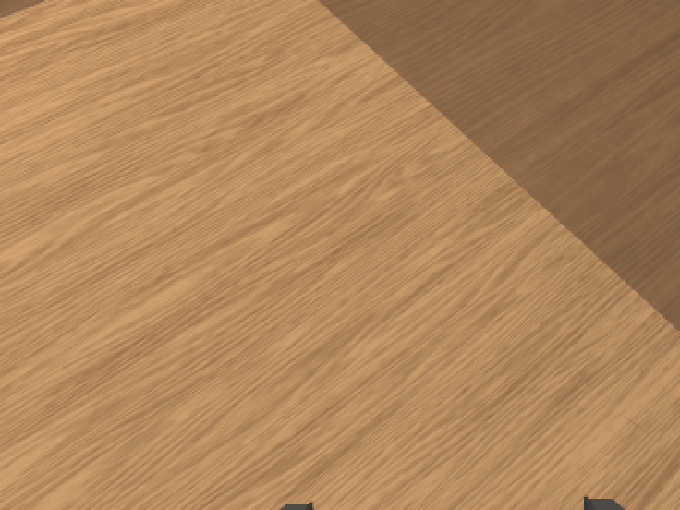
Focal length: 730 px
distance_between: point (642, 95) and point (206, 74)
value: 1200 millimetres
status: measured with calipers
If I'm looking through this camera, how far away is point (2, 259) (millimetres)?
524 millimetres
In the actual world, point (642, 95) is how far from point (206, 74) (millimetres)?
1200 millimetres
